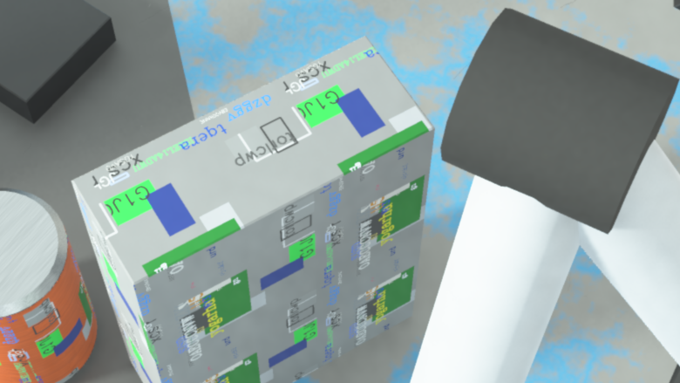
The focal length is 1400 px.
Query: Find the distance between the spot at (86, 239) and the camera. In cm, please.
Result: 83.1 centimetres.
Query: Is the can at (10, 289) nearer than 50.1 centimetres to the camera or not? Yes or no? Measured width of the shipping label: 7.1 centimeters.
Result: No.
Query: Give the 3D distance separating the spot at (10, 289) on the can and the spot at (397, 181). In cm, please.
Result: 20.2 centimetres.
